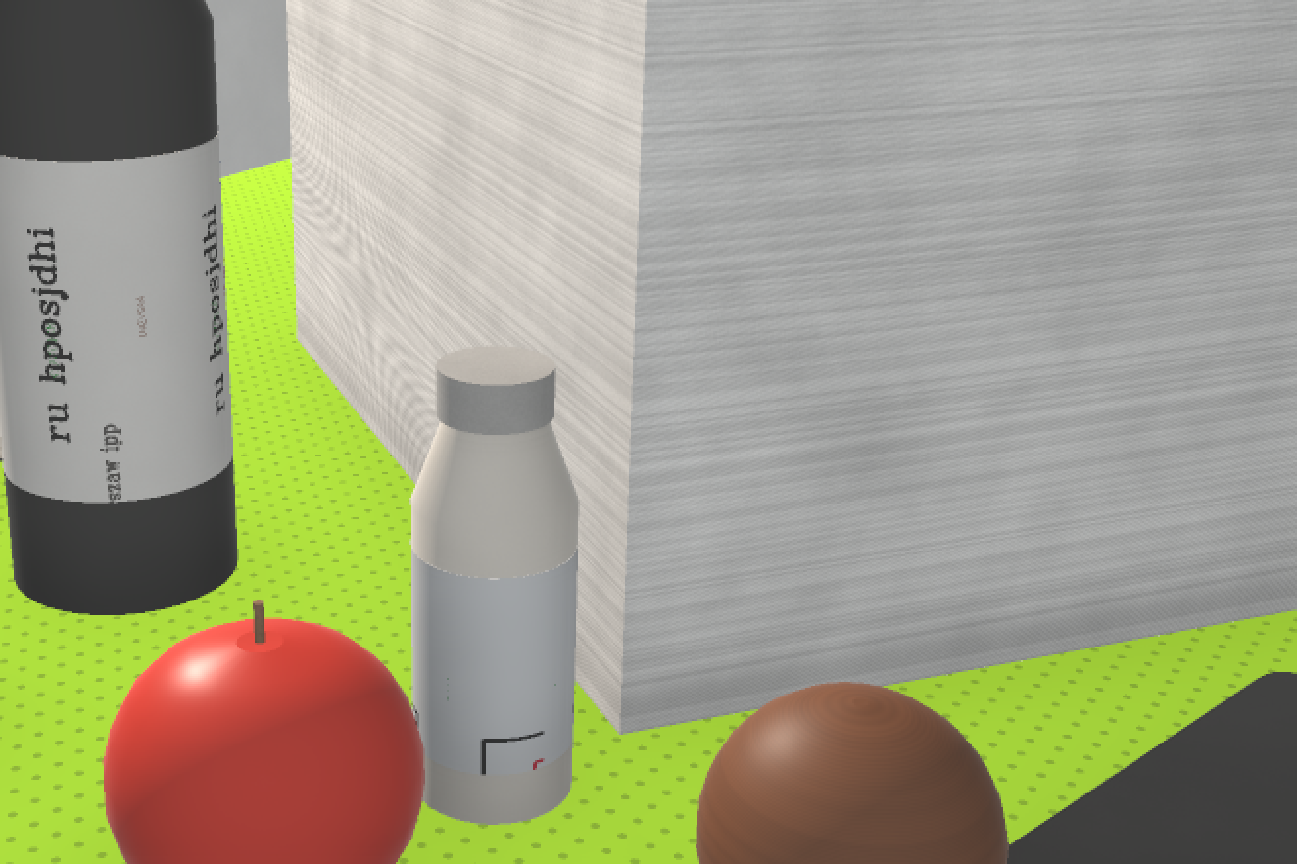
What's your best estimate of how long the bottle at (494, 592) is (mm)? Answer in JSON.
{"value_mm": 125}
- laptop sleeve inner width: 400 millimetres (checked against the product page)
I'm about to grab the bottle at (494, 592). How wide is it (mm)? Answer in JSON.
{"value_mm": 42}
